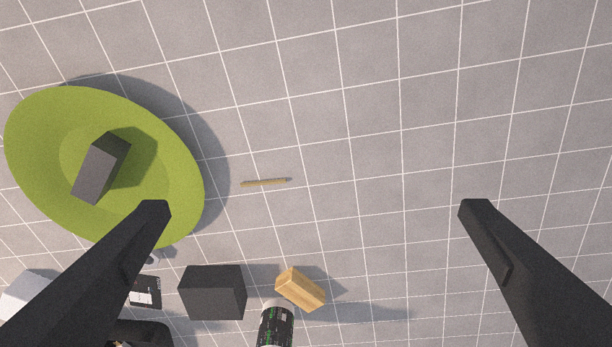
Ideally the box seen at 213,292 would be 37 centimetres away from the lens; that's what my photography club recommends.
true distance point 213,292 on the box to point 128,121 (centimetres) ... 26
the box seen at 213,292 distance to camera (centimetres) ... 47
